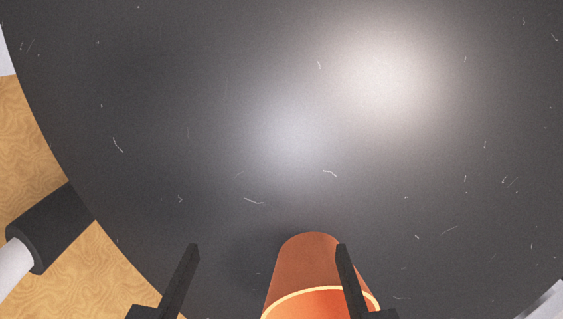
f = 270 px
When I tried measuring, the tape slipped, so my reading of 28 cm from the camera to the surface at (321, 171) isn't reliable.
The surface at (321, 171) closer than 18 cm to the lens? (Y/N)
N

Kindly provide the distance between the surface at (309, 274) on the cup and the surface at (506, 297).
Estimated: 42.6 cm.

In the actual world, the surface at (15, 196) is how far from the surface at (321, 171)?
About 61.9 cm, straight-line.

